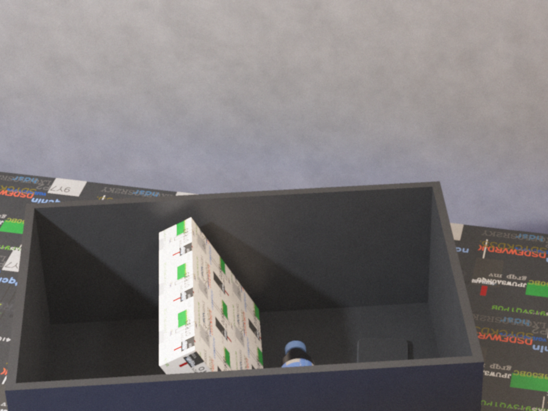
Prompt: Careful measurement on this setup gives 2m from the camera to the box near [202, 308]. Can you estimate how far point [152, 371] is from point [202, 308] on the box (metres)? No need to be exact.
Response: approximately 0.2m

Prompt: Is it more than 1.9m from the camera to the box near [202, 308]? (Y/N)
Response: Y

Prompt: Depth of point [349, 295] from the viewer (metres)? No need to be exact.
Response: approximately 2.2m

